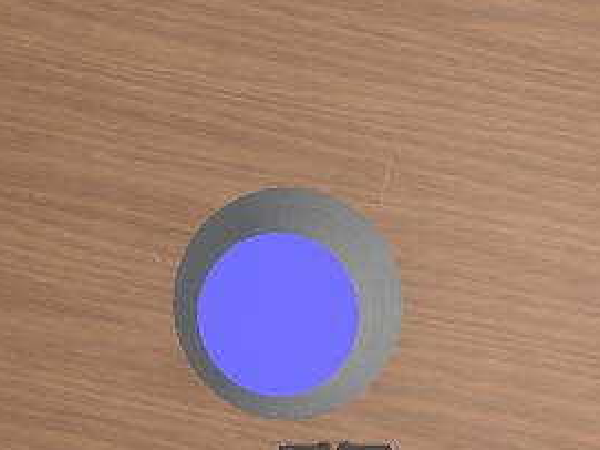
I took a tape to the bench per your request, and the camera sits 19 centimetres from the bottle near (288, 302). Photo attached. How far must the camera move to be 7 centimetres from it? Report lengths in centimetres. That comes to 12 centimetres.
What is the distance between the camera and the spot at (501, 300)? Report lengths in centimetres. The camera is 32.5 centimetres from the spot at (501, 300).
